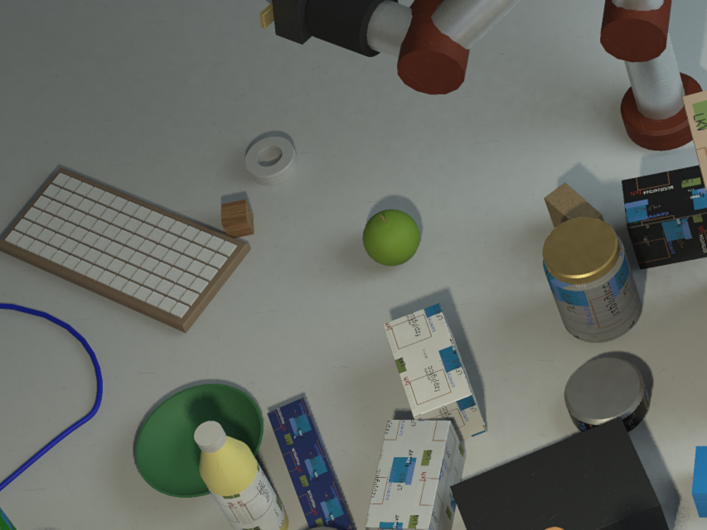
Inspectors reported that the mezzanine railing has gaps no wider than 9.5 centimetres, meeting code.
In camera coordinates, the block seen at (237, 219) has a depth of 286 centimetres.
